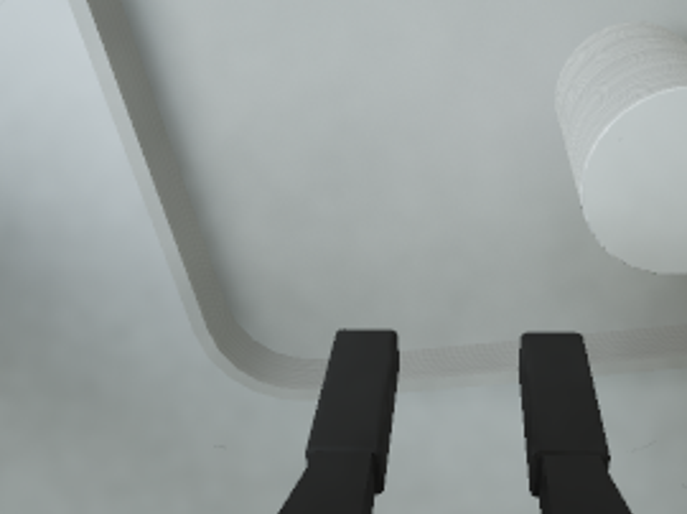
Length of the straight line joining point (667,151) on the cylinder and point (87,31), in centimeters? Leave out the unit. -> 18.1
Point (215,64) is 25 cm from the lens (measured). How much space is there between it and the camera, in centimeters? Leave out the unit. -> 25
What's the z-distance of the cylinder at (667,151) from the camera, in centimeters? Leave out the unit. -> 15.3
